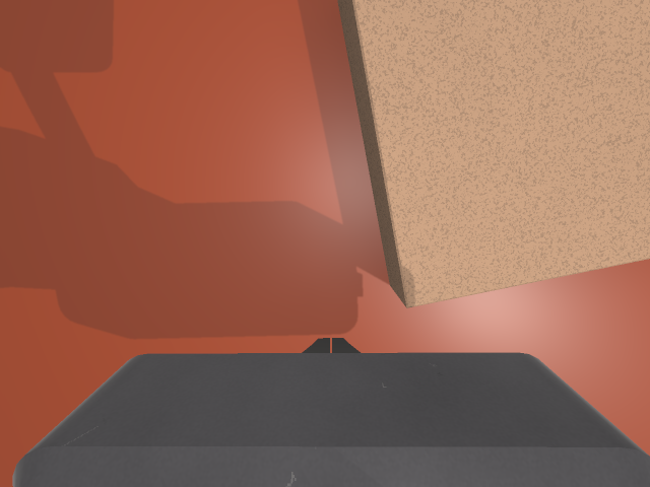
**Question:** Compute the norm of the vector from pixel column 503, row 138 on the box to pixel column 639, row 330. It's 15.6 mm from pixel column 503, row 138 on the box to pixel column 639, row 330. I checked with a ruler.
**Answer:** 15.6 mm can't be right. It looks like about 15.6 centimetres.

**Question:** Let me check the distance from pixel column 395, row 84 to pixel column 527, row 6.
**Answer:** About 5.8 centimetres, straight-line.

